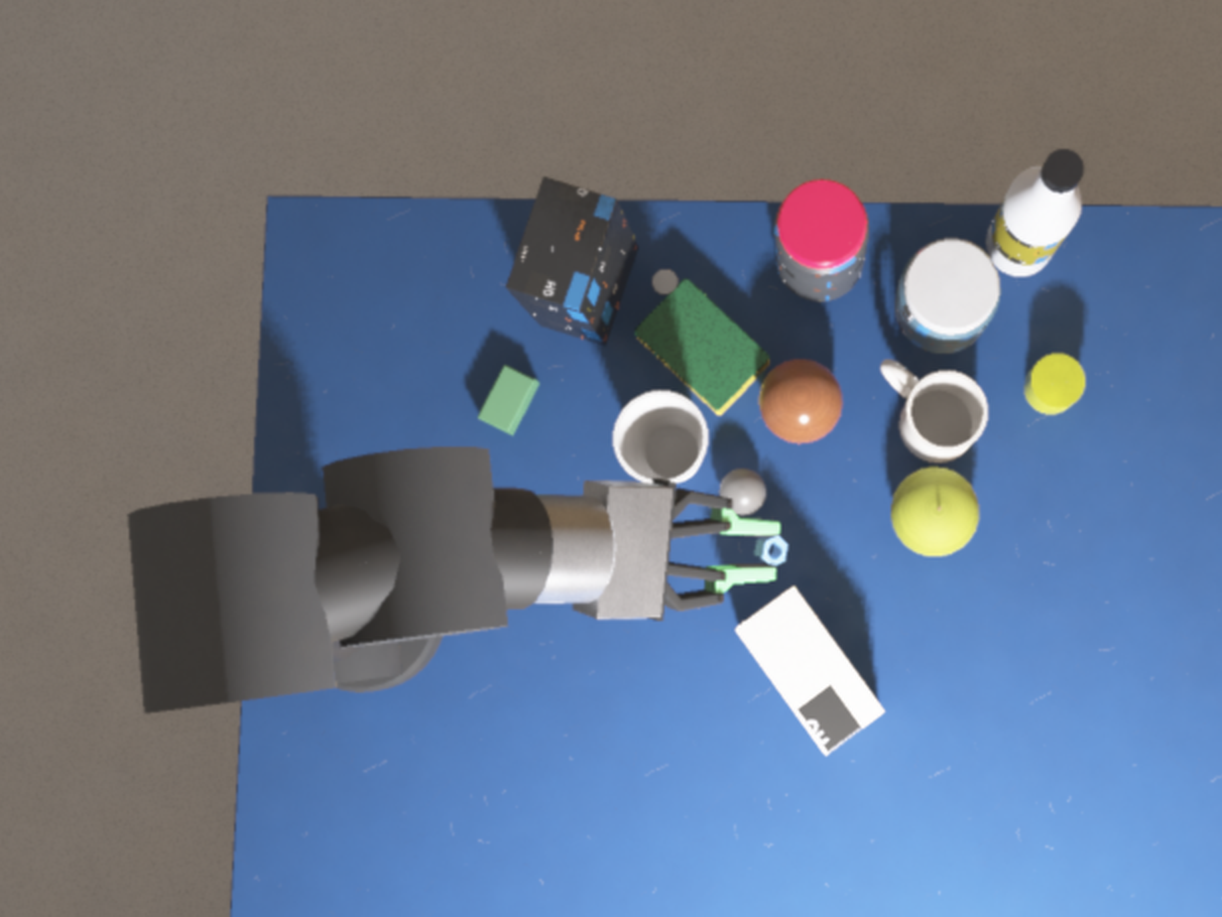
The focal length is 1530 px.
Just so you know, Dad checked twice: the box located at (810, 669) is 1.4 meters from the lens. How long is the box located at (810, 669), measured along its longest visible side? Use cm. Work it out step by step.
Distance from the camera = 140.0 cm (your figure)
Edges: (764, 607), (854, 732)
Apparent span = √((854 - 764)² + (732 - 607)²) = 154 px
Physical span = distance from the camera × apparent span / focal length = 140.0 × 154 / 1530 = 14.1 cm
